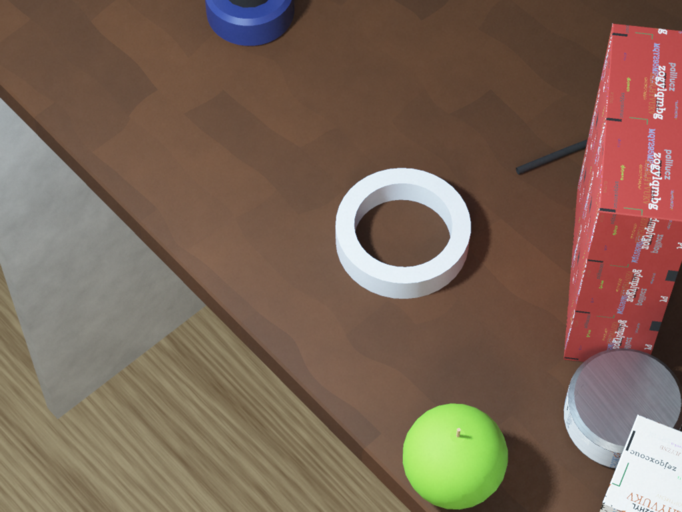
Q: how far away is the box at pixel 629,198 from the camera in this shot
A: Approx. 115.2 cm
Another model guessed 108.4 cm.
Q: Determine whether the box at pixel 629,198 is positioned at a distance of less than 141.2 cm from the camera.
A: Yes
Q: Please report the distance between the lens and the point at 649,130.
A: Approx. 117.9 cm
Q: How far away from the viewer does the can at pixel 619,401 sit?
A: Approx. 127.2 cm
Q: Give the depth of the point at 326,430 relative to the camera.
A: Approx. 212.7 cm
